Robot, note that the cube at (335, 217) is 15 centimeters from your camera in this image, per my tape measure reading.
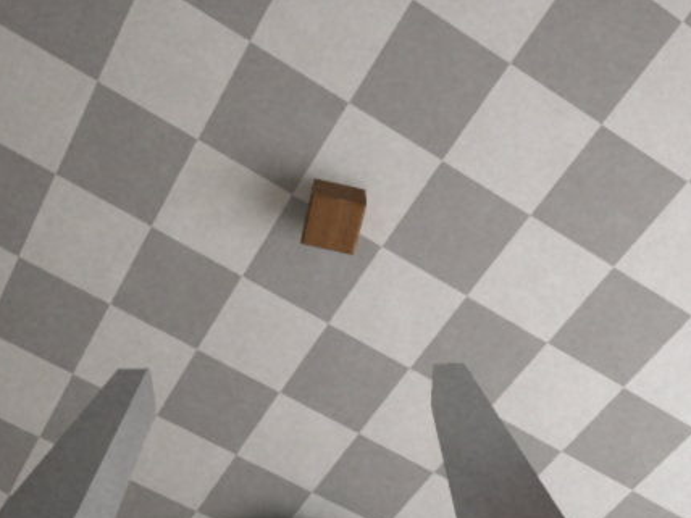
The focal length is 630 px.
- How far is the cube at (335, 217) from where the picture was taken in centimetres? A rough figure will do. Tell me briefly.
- In camera coordinates, the cube at (335, 217) has a depth of 15 centimeters.
